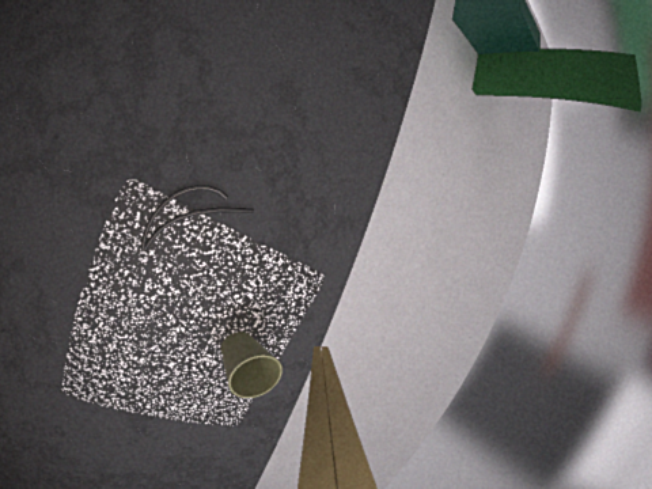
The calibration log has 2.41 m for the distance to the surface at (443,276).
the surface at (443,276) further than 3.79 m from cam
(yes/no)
no
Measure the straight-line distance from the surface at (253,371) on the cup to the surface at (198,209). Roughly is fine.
0.28 m
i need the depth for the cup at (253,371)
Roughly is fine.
0.44 m
